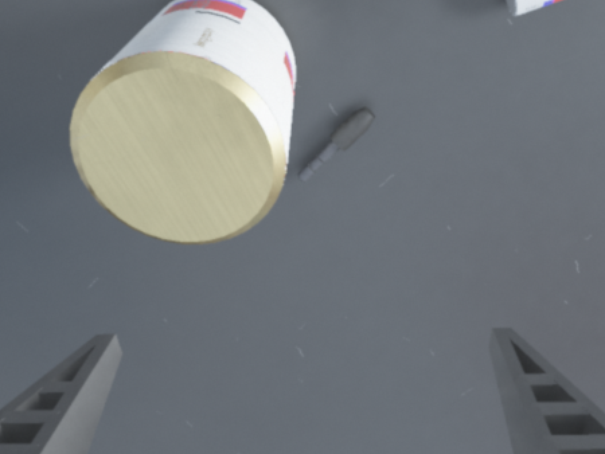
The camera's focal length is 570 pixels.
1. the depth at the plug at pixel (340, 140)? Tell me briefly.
About 30.1 centimeters.
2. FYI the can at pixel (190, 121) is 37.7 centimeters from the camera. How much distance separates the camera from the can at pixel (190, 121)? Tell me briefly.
From what you told me, 37.7 centimeters.
